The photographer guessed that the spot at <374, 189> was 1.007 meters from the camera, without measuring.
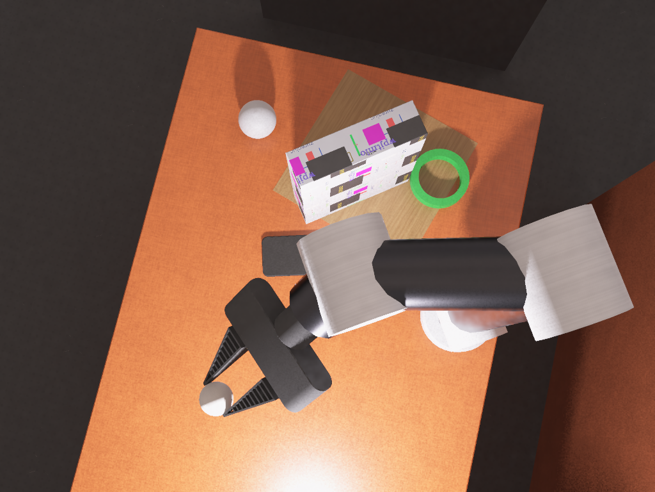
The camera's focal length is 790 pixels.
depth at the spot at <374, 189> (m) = 1.338
